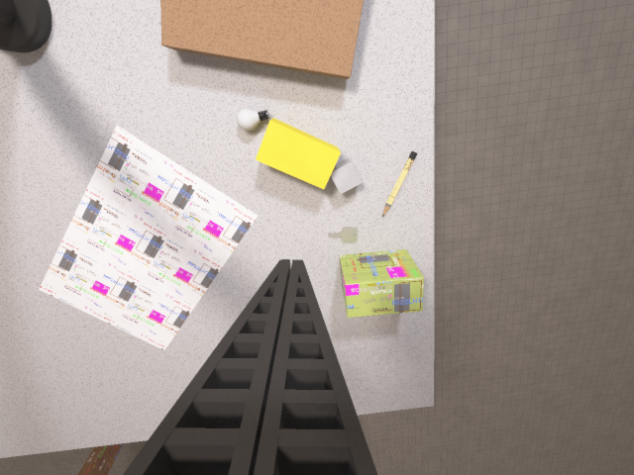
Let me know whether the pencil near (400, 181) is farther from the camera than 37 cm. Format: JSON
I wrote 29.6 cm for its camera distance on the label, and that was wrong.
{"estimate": true}

